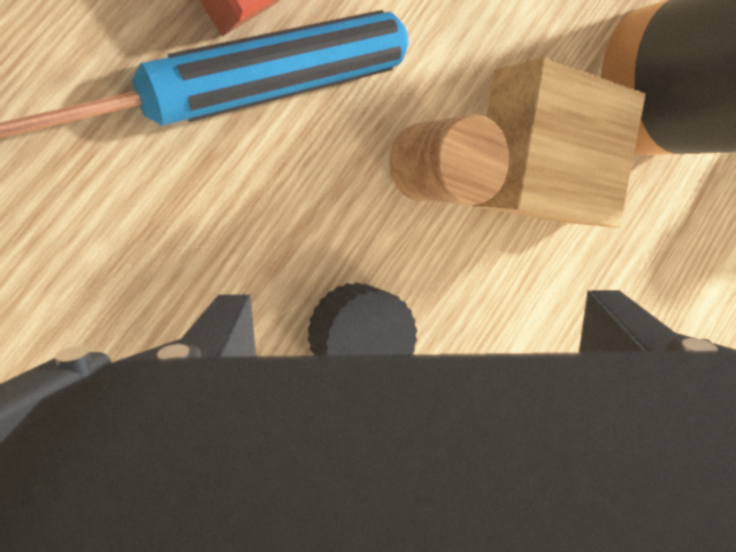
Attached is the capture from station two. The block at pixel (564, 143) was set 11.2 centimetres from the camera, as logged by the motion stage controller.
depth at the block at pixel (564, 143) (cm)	11.2
